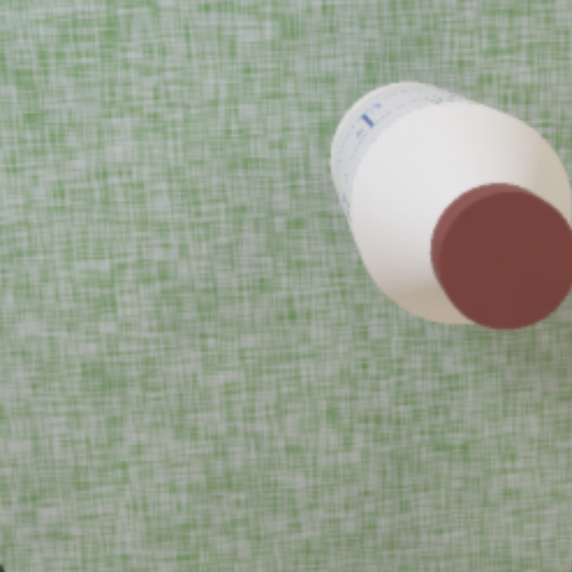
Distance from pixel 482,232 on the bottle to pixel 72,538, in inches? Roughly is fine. Approx. 10 inches
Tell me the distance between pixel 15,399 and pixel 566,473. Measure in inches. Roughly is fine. Approx. 8 inches
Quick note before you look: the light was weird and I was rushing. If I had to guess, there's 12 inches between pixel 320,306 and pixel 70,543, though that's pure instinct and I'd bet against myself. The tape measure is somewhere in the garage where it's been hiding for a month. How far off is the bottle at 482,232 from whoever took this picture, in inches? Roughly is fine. Approx. 9 inches
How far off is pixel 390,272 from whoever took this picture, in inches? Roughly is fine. Approx. 10 inches
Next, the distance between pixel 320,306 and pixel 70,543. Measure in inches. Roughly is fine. Approx. 5 inches
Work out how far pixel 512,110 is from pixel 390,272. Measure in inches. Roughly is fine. Approx. 6 inches
